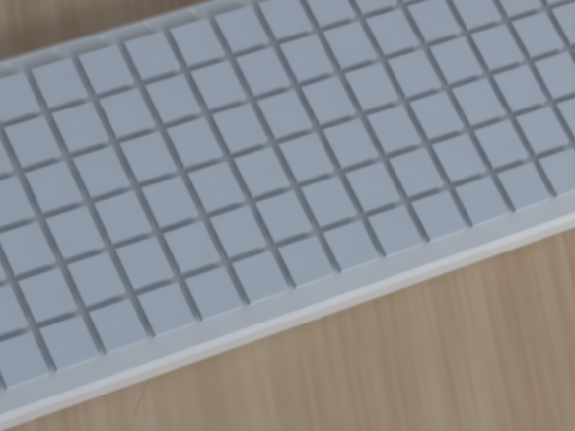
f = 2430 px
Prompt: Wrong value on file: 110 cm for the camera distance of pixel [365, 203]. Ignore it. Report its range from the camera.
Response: 89.3 cm.

